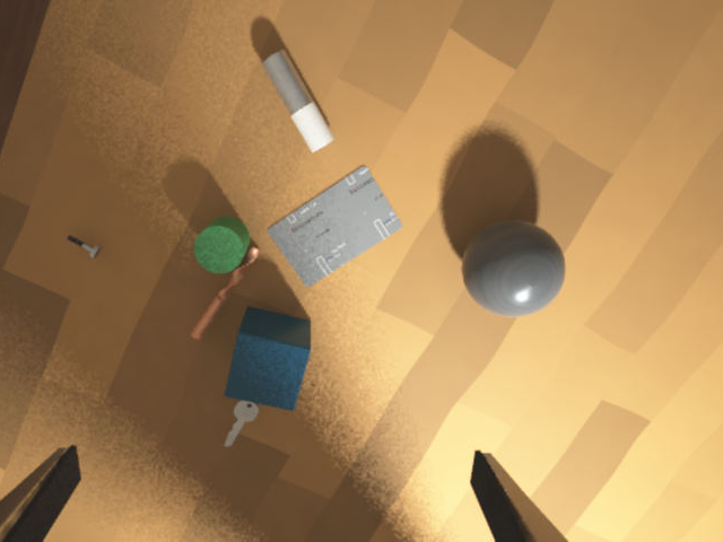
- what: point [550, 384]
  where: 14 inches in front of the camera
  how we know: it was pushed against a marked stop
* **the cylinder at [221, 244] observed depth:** 10.7 inches
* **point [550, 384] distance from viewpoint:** 14 inches
